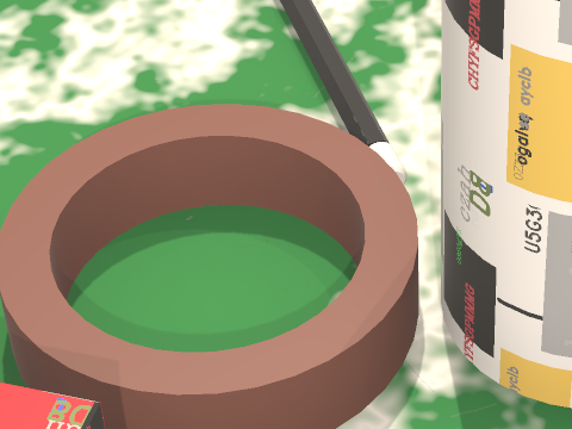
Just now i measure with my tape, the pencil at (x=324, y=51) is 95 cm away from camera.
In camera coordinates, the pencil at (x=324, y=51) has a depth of 95 cm.
